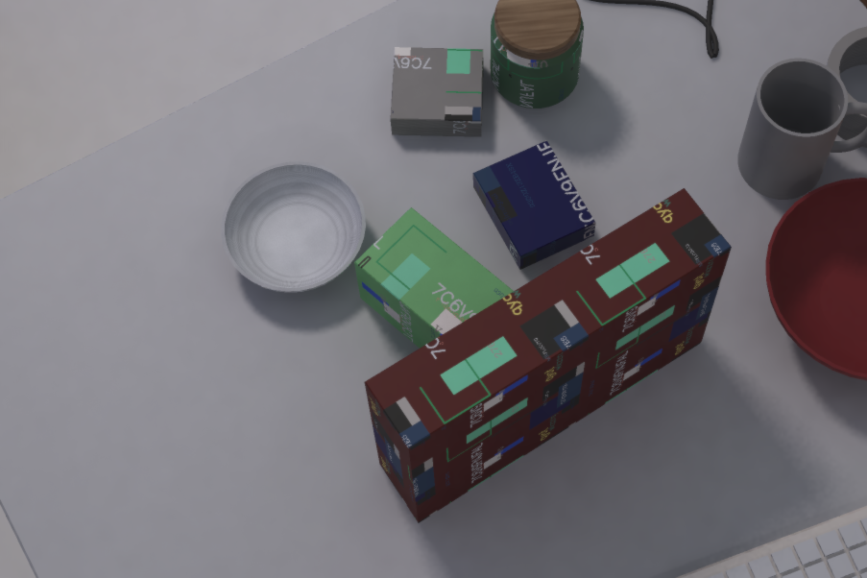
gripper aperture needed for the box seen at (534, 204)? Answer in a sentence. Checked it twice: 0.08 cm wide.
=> It looks closer to 0.08 m, so I'd double-check that 0.08 cm.
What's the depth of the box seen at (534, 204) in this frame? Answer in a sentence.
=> It's about 1.37 m away.
